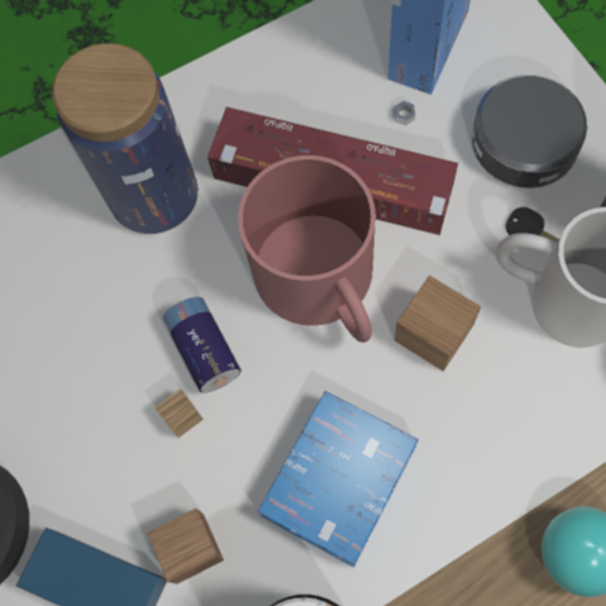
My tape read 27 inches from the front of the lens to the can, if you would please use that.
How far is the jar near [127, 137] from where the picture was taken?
22.4 inches from the camera.
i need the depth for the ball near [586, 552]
It's 22.2 inches away.
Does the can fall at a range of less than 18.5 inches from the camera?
no
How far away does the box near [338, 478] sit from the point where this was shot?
That's 23.8 inches.
